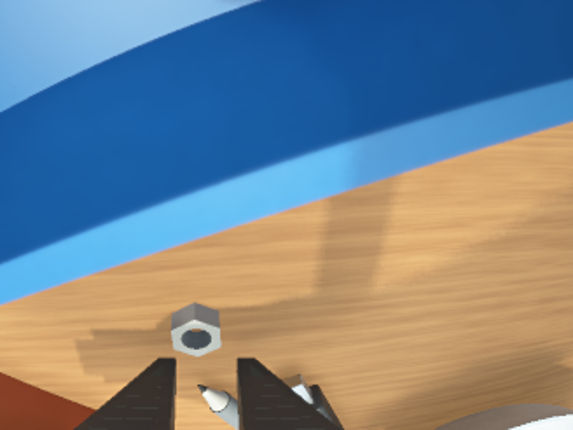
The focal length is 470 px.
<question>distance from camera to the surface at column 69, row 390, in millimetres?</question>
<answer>Approx. 134 mm.</answer>
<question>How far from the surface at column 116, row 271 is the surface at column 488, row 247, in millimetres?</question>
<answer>Approx. 102 mm.</answer>
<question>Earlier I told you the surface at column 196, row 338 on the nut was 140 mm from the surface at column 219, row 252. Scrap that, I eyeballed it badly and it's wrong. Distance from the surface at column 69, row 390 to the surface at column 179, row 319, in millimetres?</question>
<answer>Approx. 55 mm.</answer>
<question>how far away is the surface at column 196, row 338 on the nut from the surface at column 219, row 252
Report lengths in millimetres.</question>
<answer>Approx. 28 mm.</answer>
